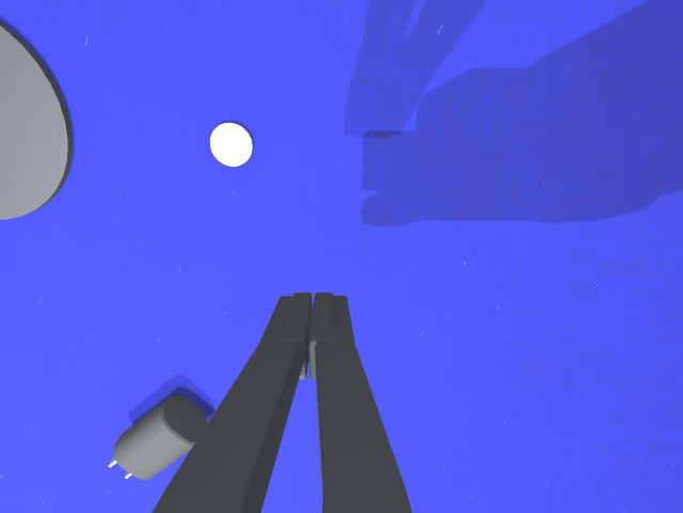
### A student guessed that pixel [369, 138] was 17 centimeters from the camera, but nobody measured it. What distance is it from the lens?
The distance between the lens and pixel [369, 138] is 18.3 centimeters.

